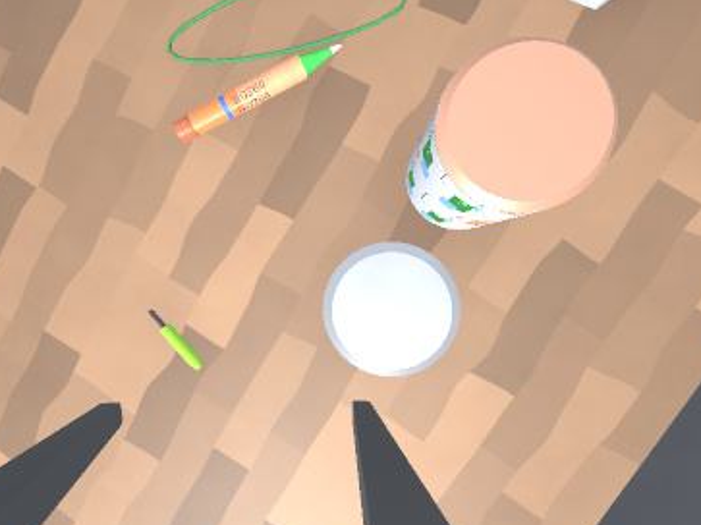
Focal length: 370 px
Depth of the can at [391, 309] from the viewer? 14.3 cm
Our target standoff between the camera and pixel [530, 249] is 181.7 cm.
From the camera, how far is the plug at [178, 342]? 27.1 cm
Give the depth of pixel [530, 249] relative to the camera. 27.5 cm
